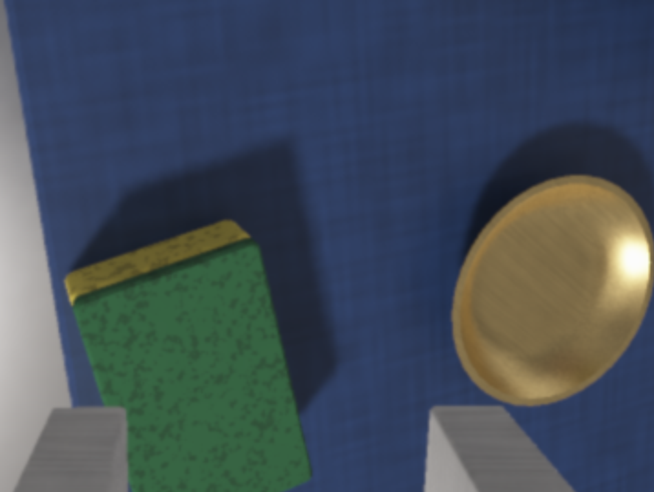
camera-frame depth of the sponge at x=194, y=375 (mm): 224
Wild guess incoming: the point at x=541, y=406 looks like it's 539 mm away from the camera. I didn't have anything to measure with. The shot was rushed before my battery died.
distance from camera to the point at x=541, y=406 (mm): 328
